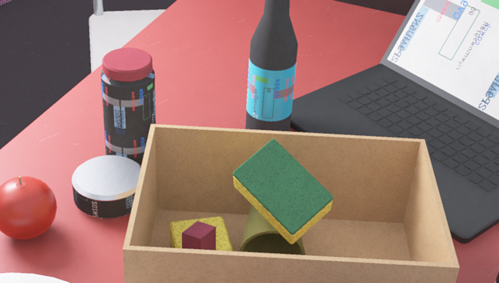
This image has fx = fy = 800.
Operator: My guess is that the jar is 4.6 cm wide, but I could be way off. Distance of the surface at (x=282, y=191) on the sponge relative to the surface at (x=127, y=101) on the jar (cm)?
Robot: About 24.2cm.
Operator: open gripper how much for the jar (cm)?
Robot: About 6.1cm.
